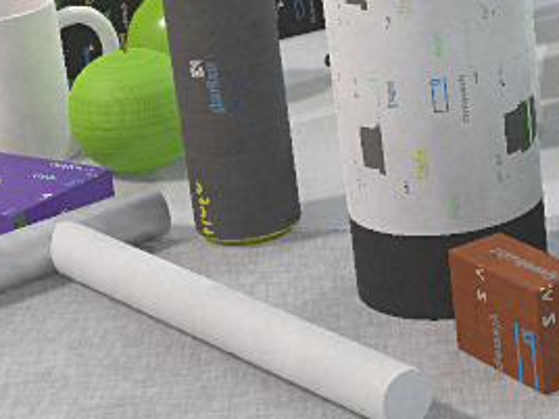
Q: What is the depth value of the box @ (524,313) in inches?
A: I'd estimate 31 inches.
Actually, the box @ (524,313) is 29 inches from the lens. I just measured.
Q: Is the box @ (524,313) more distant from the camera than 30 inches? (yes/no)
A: no
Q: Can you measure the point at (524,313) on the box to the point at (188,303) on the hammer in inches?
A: I get 6 inches.
